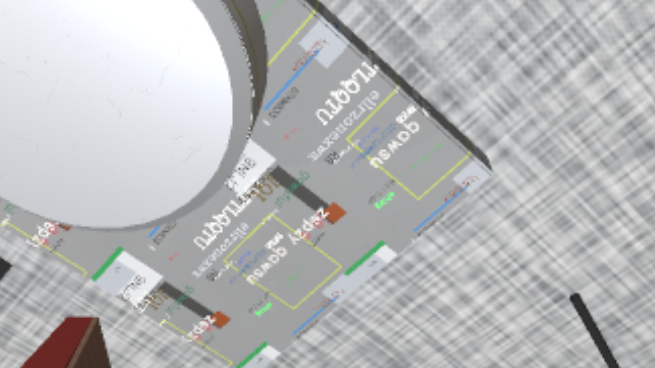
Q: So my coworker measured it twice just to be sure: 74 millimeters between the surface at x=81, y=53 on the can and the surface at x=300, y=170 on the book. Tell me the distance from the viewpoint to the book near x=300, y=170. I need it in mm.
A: 198
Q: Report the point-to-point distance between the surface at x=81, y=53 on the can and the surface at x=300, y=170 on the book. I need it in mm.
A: 74
